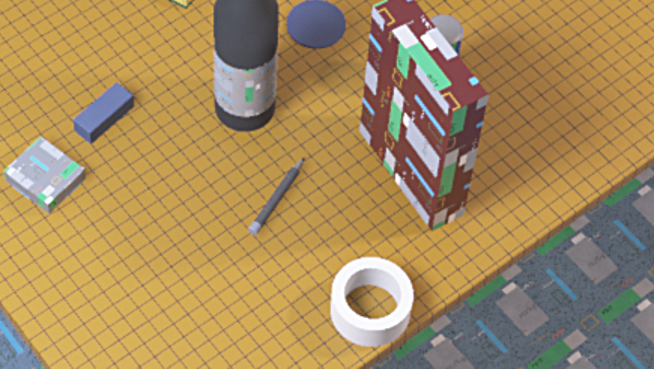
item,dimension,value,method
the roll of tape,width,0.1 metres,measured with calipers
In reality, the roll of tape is 0.1 metres wide.
